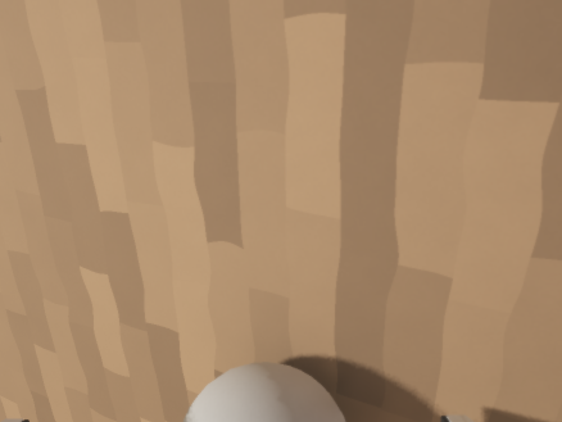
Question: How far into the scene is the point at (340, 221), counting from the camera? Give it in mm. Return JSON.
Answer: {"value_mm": 98}

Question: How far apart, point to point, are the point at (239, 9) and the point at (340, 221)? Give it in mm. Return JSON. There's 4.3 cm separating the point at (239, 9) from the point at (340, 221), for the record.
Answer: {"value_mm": 43}

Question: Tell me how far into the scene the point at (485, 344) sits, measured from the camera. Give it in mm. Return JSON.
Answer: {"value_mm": 85}

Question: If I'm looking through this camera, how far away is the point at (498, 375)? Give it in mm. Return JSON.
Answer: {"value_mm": 86}

